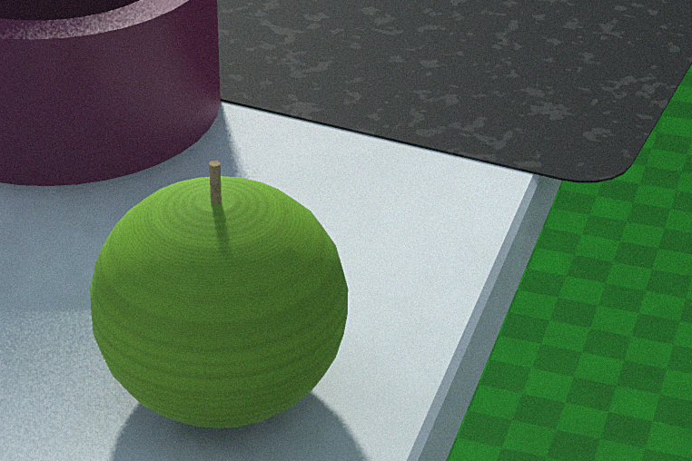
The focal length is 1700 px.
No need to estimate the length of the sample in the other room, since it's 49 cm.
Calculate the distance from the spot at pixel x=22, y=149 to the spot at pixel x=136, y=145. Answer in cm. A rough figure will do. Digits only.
3
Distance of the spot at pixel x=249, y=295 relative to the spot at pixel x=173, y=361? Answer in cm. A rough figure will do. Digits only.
2
